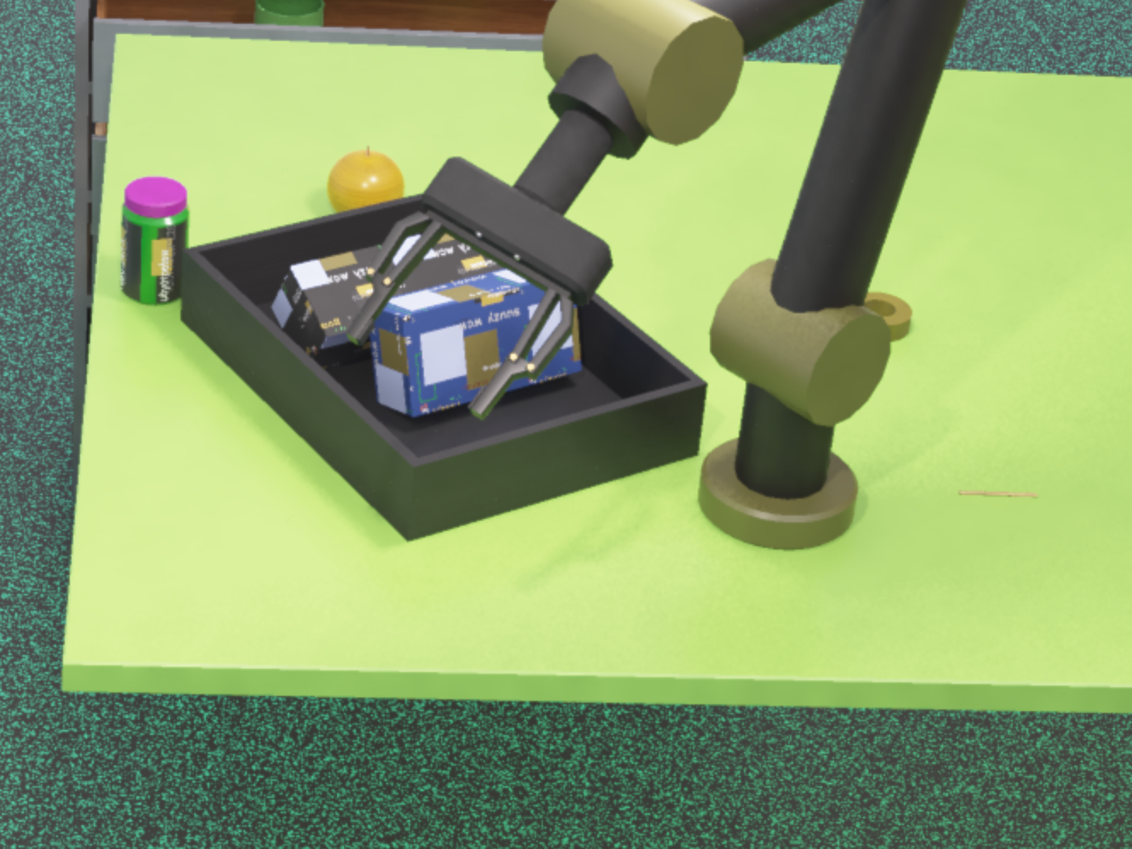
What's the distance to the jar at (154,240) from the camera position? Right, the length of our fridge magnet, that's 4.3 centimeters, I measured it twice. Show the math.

Actual span ≈ 11.9 cm
Edges: (155, 176), (155, 305)
Span in pixels = 305 - 176 = 129 px
Focal length ≈ 3140 px
Depth = focal length × actual span / span in pixels = 3140 × 11.9 / 129 = 289.7 cm
